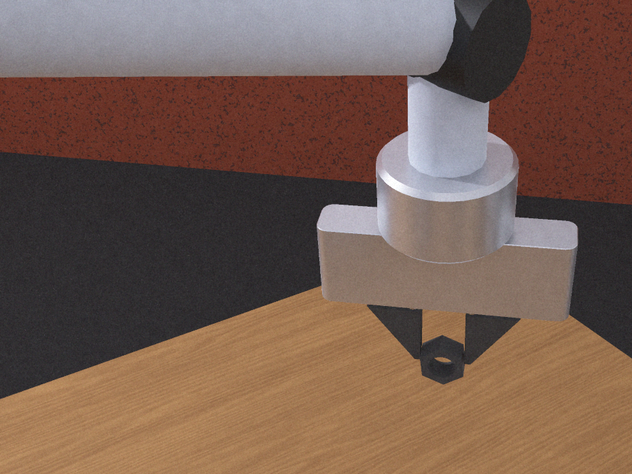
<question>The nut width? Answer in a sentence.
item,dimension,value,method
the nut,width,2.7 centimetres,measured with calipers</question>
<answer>The answer is 2.7 centimetres.</answer>
